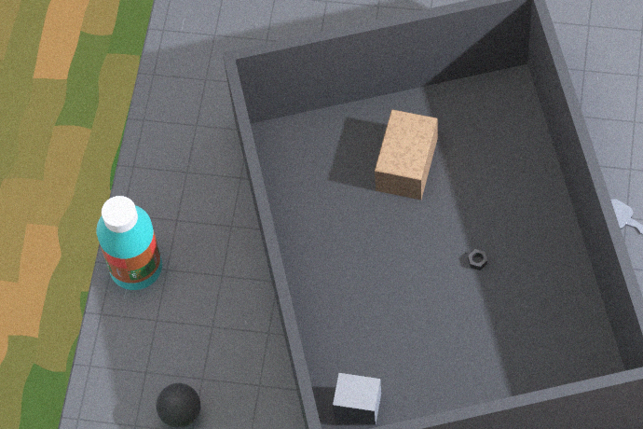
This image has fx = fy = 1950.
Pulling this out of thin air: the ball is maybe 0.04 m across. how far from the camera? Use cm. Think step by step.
Real size ≈ 3.8 cm
Edge pixels: (162, 421), (193, 390)
Apparent size = √((193 - 162)² + (421 - 390)²) = 44 px
Distance = focal length × real size / apparent size = 1950 × 3.8 / 44 = 168.4 cm
